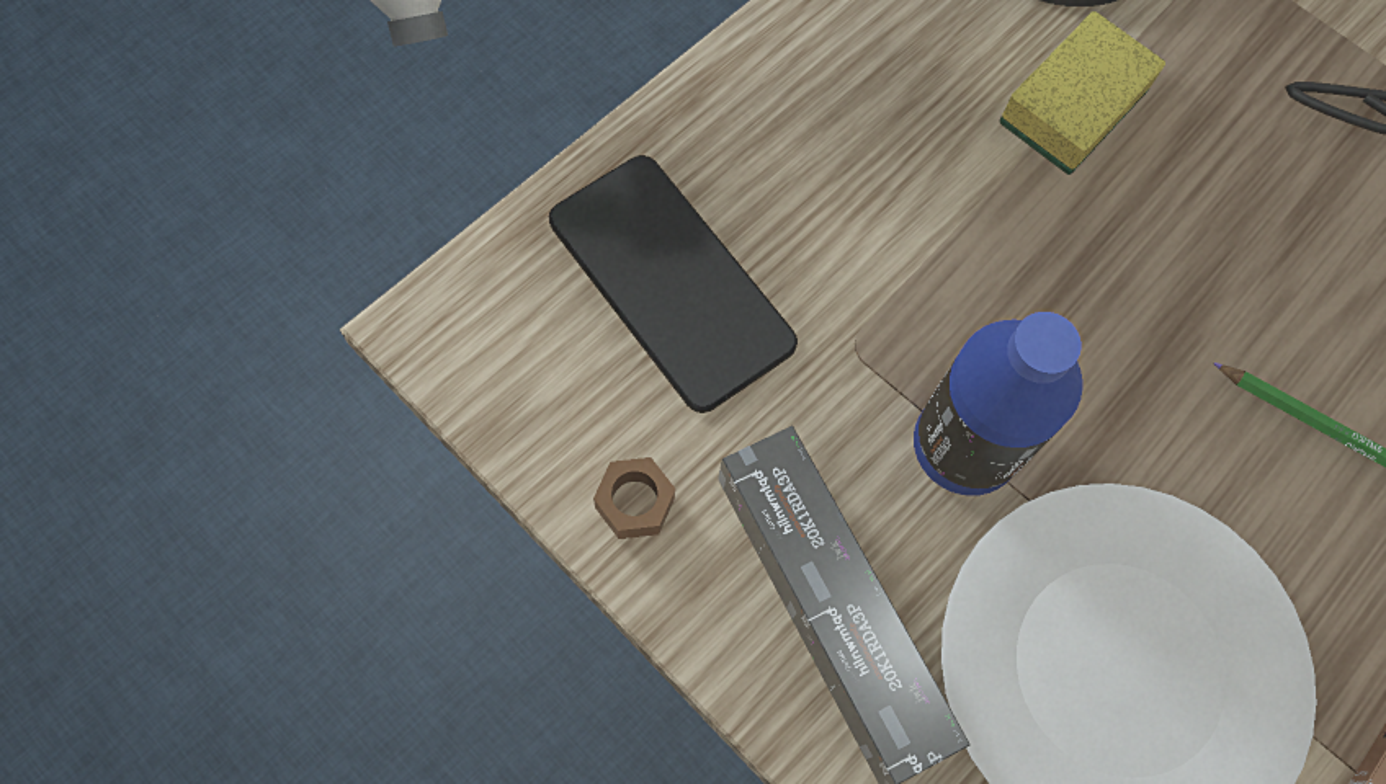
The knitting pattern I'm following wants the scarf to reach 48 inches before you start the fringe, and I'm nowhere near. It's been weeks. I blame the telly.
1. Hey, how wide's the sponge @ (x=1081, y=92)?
around 2 inches
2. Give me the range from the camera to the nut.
around 26 inches
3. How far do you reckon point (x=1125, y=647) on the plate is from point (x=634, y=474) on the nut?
around 11 inches
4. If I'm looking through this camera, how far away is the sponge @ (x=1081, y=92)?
around 29 inches
